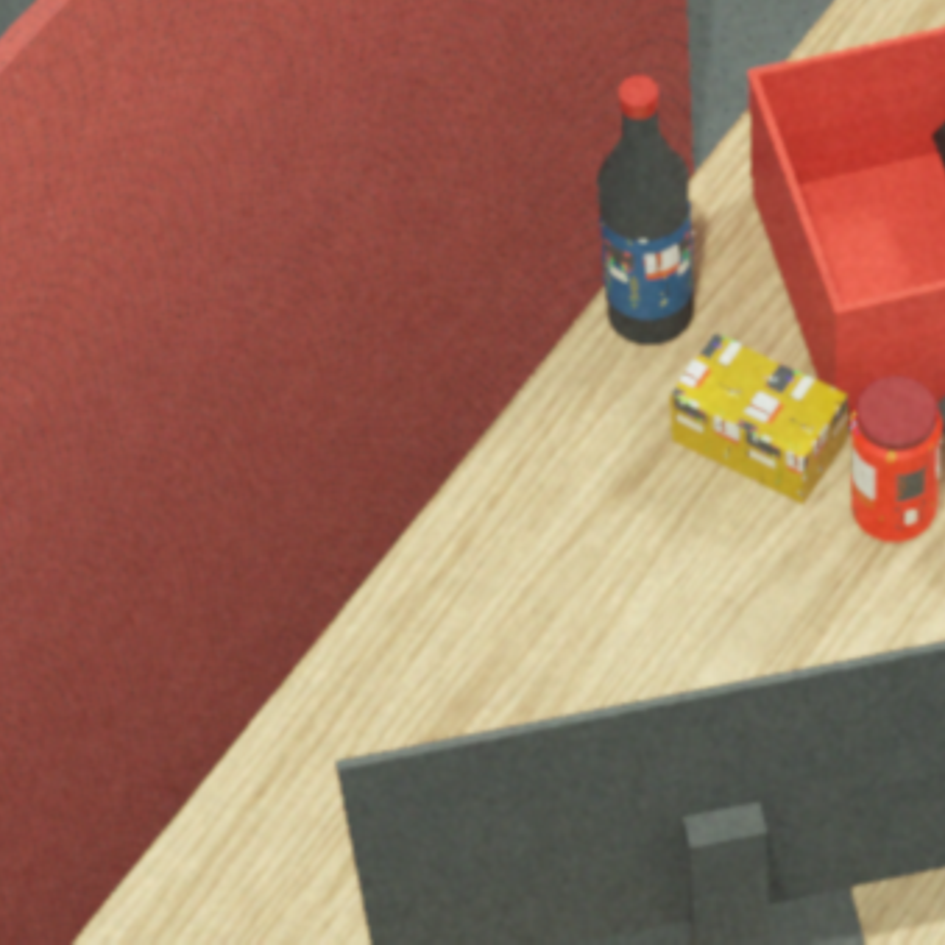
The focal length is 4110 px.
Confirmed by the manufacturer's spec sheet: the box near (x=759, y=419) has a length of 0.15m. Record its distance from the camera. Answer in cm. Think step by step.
Actual span ≈ 15.0 cm (from the question)
Edges: (681, 378), (838, 456)
Span in pixels = sqrt((838 - 681)^2 + (456 - 378)^2) = 175 px
Depth = focal length * actual span / span in pixels = 4110 * 15.0 / 175 = 352.3 cm
